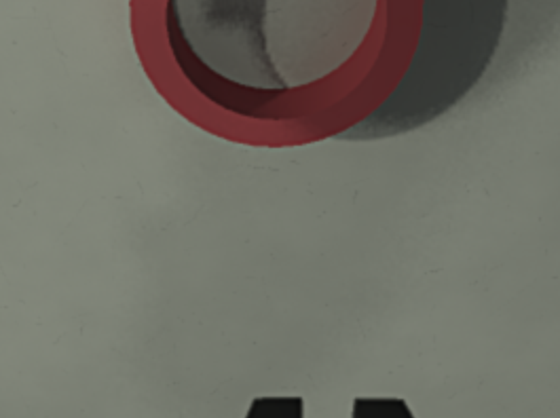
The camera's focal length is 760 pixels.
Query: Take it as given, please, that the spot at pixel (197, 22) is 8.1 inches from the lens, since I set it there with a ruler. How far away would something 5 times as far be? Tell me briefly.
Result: Going by the figure you gave, it's 40.5 inches.
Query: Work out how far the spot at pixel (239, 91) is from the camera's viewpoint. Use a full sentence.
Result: Along the camera's viewing axis, the spot at pixel (239, 91) is 8.4 inches out.
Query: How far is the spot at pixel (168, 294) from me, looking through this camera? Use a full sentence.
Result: The range from the camera to the spot at pixel (168, 294) is 10.5 inches.
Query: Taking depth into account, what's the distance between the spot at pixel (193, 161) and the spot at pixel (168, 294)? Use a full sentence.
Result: Taking depth into account, the spot at pixel (193, 161) and the spot at pixel (168, 294) are 2.3 inches apart.
